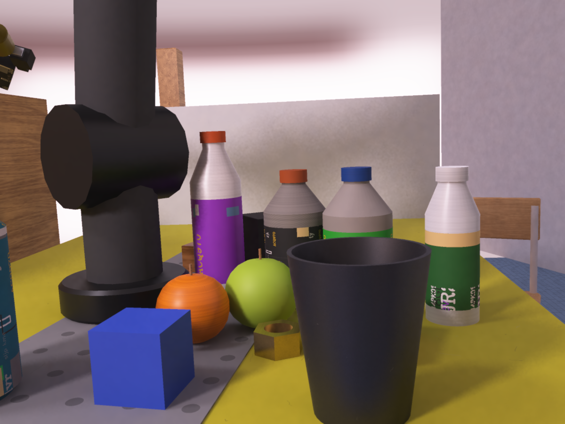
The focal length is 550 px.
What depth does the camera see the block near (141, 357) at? 36.9 centimetres.
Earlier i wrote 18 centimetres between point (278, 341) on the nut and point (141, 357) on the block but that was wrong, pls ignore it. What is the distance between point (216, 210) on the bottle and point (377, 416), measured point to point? 34.5 centimetres.
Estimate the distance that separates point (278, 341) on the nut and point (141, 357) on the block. 12 centimetres.
